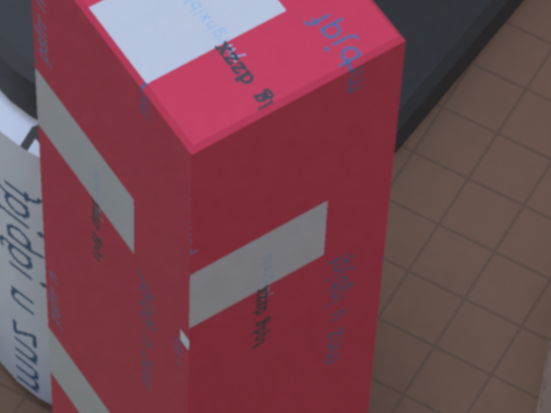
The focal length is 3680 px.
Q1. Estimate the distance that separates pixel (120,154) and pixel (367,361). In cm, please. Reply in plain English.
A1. A straight line from pixel (120,154) to pixel (367,361) would be 7.7 centimeters long.

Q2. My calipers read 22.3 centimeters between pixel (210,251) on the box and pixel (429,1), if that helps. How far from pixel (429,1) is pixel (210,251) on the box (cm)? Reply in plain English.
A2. A string stretched from pixel (210,251) on the box to pixel (429,1) would measure 22.3 centimeters.

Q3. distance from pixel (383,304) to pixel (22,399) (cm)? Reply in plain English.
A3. Measured in 3D, the distance from pixel (383,304) to pixel (22,399) is 7.4 centimeters.

